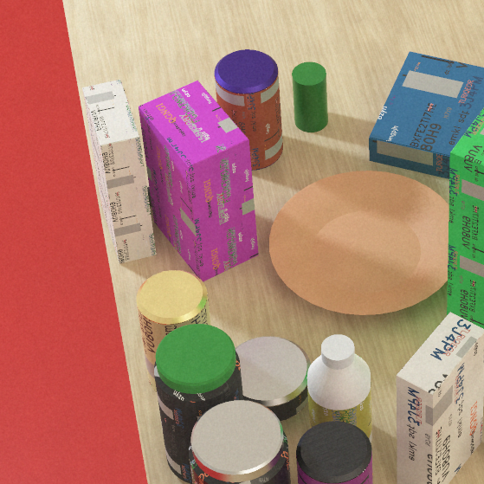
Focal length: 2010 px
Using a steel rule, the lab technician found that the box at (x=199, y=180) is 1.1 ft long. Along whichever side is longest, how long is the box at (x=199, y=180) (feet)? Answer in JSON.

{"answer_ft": 1.1}

